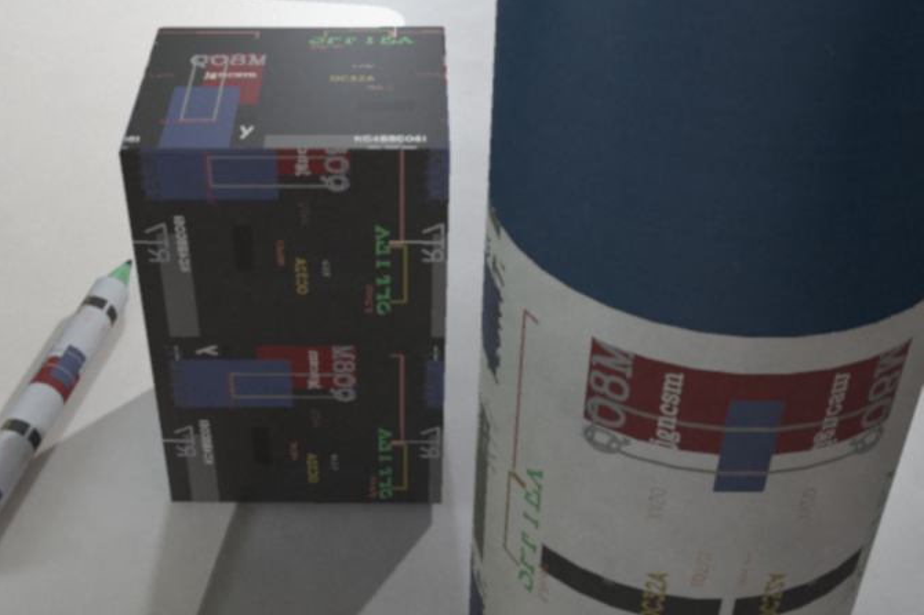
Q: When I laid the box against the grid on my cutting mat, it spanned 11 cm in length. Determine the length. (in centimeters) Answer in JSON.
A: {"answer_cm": 11}
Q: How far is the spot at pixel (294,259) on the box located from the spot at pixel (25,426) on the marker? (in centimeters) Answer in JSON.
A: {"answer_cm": 9.5}
